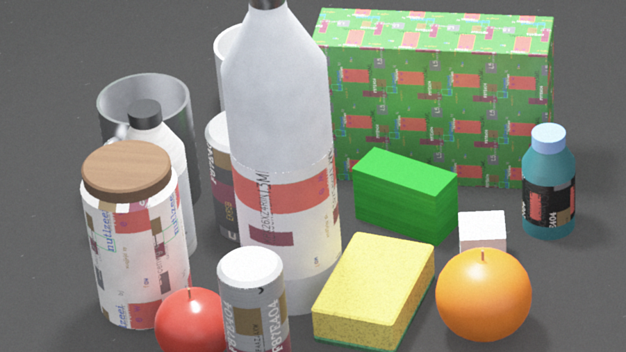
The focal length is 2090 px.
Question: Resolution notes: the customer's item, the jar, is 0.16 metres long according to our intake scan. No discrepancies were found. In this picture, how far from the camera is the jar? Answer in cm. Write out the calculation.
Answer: True size = 16.0 cm (from the question)
Edge pixels: (121, 140), (152, 328)
Apparent size = √((152 − 121)² + (328 − 140)²) = 191 px
Distance from the camera = focal length × true size / apparent size = 2090 × 16.0 / 191 = 175.1 cm
